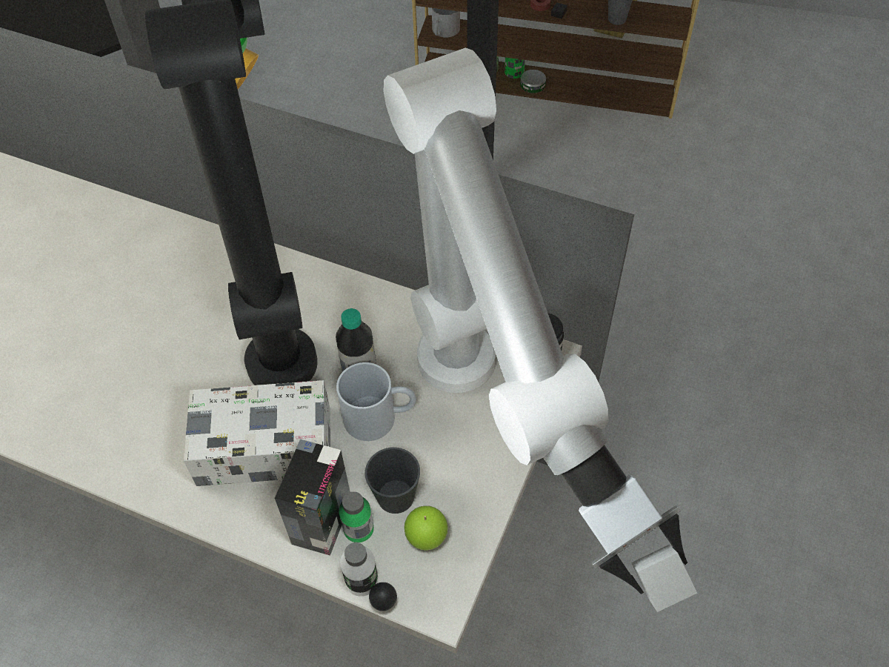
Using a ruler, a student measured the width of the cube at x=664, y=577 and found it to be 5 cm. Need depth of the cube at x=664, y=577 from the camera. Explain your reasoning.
Physical span ≈ 5.0 cm (your figure)
Edge pixels: (643, 588), (684, 567)
Span in pixels = √((684 − 643)² + (588 − 567)²) = 46 px
Focal length ≈ 970 px
Depth = focal length × physical span / span in pixels = 970 × 5.0 / 46 = 105.4 cm
